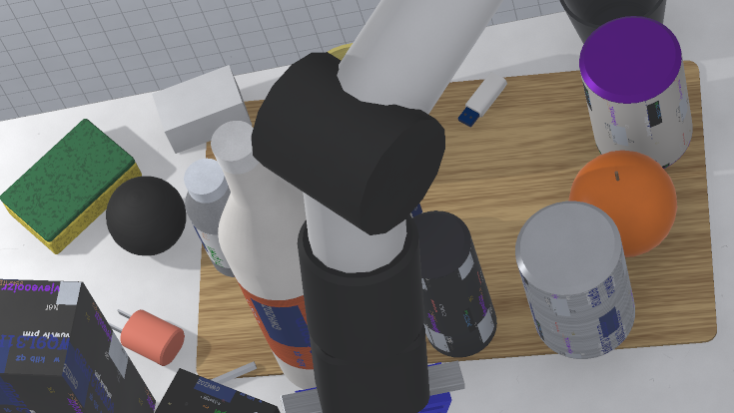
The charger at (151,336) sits 1.89 metres from the camera.
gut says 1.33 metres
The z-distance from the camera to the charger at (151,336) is 1.89 metres.
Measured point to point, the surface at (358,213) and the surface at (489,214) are 0.68 metres apart.
